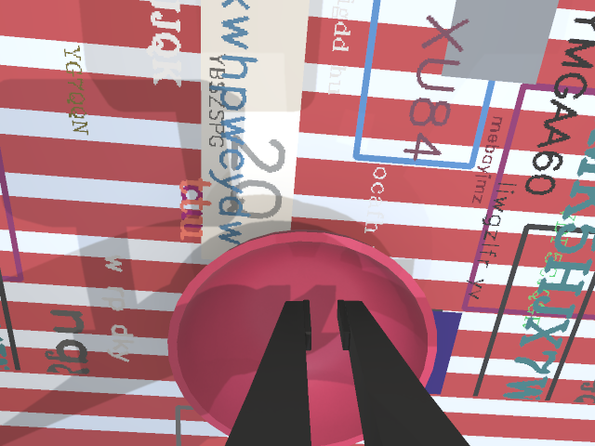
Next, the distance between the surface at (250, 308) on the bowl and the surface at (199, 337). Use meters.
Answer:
0.021
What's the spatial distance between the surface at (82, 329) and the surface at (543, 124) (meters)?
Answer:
0.184
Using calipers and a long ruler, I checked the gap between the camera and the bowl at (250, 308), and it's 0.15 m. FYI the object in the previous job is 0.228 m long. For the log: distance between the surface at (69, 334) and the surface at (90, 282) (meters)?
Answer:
0.026
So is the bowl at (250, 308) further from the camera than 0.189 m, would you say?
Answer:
No
